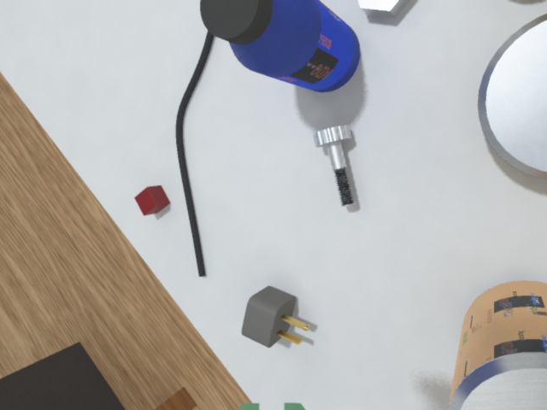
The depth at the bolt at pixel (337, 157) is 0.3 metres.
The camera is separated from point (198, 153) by 0.374 metres.
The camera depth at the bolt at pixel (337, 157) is 0.3 metres.
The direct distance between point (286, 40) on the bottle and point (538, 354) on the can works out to 0.18 metres.
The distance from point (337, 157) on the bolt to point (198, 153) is 0.132 metres.
